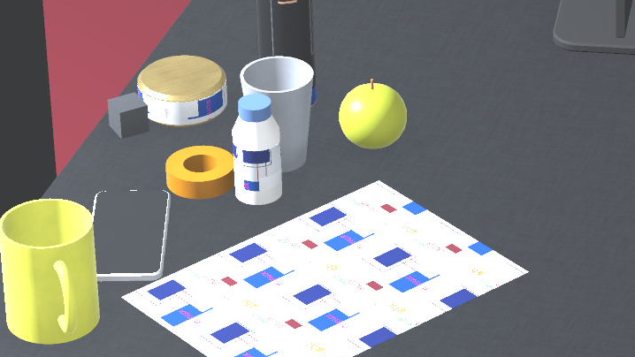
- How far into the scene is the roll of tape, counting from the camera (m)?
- 3.69 meters
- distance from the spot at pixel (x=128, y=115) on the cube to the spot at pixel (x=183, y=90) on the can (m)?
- 0.06 meters
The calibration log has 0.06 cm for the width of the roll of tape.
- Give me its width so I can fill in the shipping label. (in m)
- 0.06 cm can't be right. It looks like about 0.06 meters.
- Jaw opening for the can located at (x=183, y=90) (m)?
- 0.08 meters
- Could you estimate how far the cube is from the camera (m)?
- 3.77 meters
